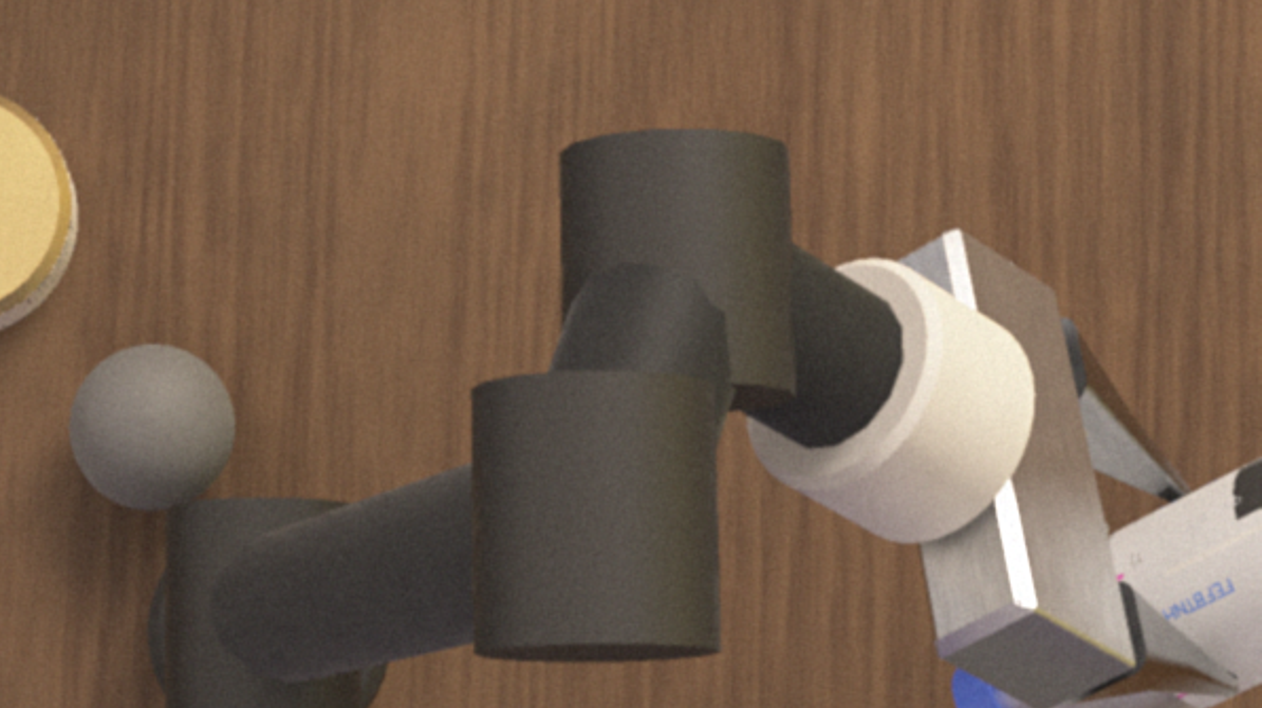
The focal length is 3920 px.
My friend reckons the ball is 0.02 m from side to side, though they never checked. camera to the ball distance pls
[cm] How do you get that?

Actual size ≈ 5.6 cm
Edge pixels: (94, 485), (211, 368)
Size in the image = √((211 − 94)² + (485 − 368)²) = 165 px
Depth = focal length × actual size ÷ size in the image = 3920 × 5.6 ÷ 165 = 133.0 cm
